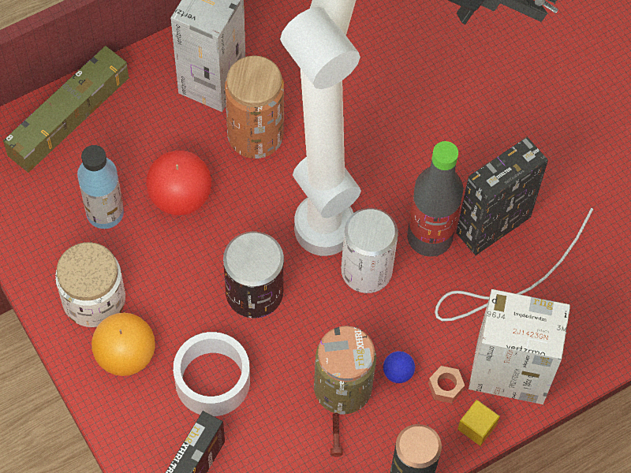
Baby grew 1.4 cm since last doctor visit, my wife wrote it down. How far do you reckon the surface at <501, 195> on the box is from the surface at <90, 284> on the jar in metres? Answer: 0.51 m
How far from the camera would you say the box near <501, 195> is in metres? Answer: 2.11 m
